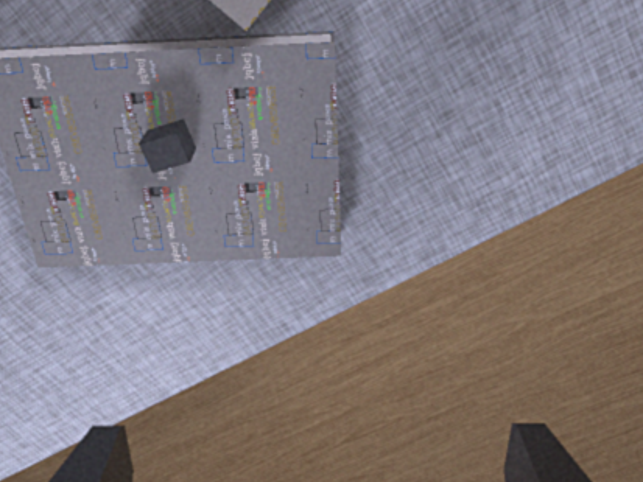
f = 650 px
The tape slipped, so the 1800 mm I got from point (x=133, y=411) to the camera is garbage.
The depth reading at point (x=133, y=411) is 542 mm.
